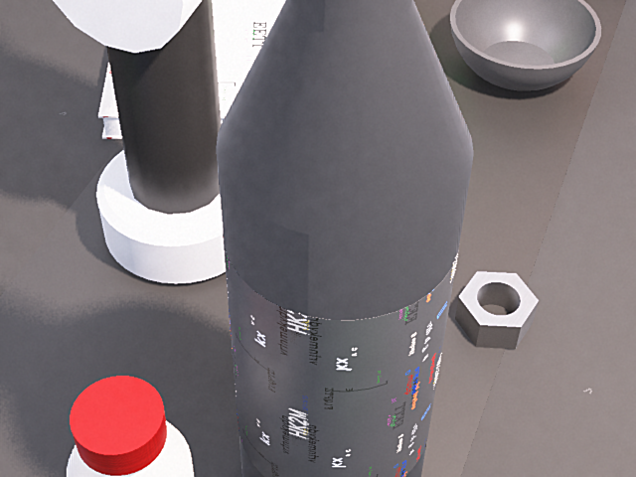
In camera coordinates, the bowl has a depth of 646 mm.
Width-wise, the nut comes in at 35 mm.
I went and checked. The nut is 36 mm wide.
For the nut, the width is 36 mm.
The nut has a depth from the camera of 513 mm.
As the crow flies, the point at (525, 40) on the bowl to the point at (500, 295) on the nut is 211 mm.
